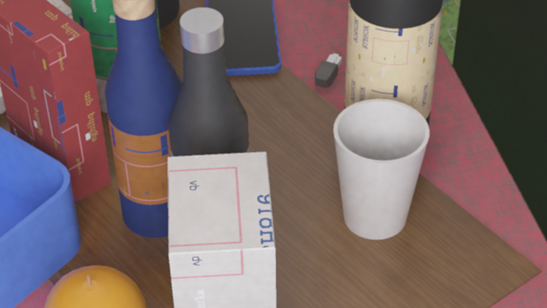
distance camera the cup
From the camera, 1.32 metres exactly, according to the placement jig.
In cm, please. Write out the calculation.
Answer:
Depth = 132.0 cm (given)
Answer: 132.0 cm
